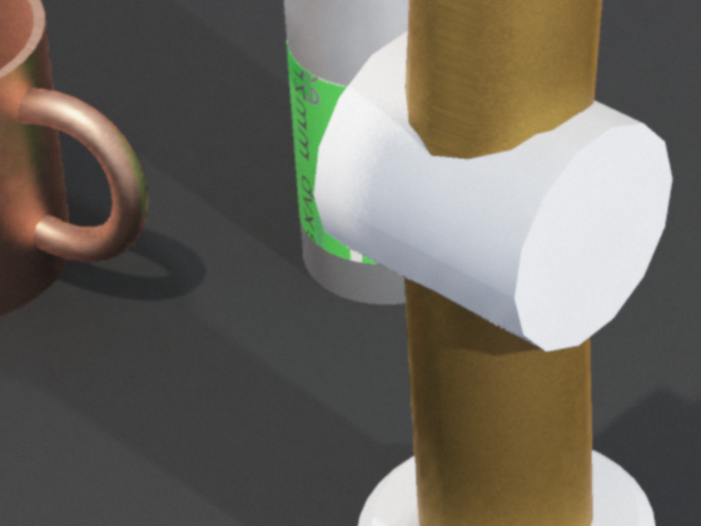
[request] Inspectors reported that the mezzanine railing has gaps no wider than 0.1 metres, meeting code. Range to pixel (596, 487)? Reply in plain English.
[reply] The camera sees pixel (596, 487) at a depth of 1.061 metres.
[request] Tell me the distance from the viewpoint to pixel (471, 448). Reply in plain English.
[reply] Measured from the camera, pixel (471, 448) is 1.011 metres away.
